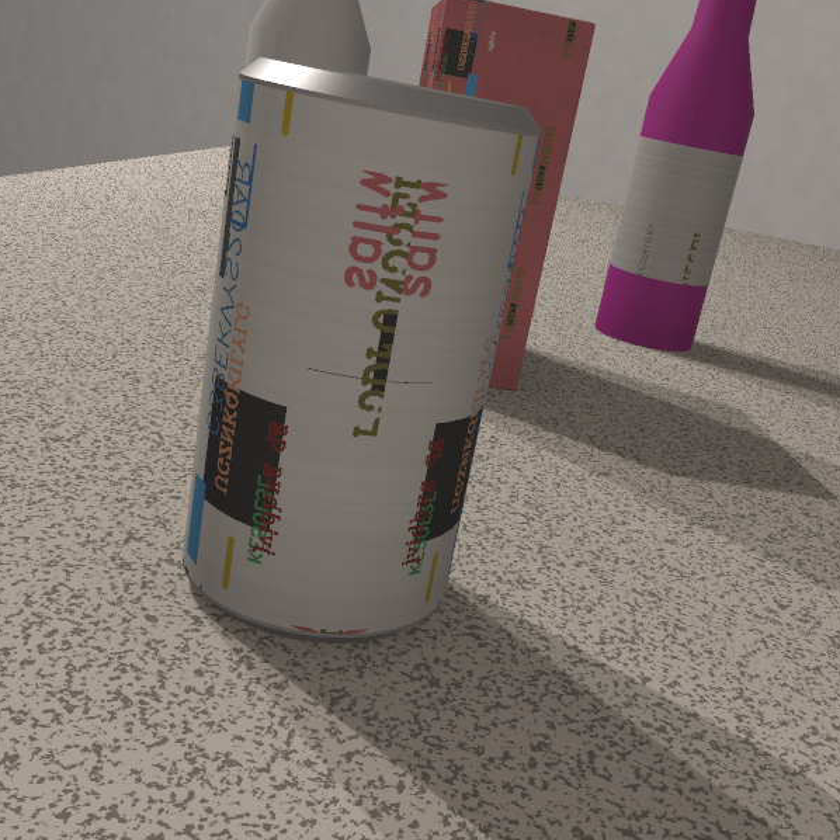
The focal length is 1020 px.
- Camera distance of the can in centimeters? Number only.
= 20.6
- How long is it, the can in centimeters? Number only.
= 11.9
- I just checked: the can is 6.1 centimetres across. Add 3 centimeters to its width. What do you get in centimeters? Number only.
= 9.1
